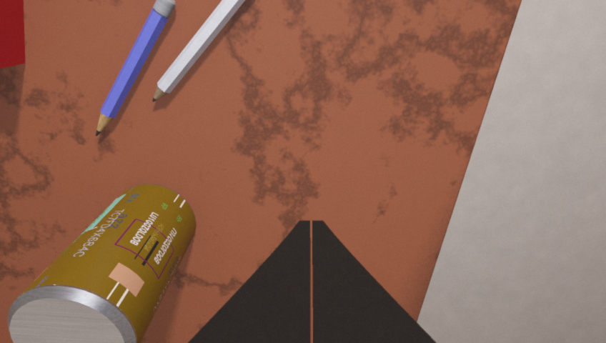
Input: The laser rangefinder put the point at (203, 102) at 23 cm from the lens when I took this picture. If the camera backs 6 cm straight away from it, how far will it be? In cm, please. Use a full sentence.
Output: That would be 29 cm.
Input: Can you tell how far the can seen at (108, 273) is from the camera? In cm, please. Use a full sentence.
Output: Along the camera's viewing axis, the can seen at (108, 273) is 17.2 cm out.
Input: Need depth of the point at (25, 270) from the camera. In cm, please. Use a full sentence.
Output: In camera coordinates, the point at (25, 270) has a depth of 28.6 cm.
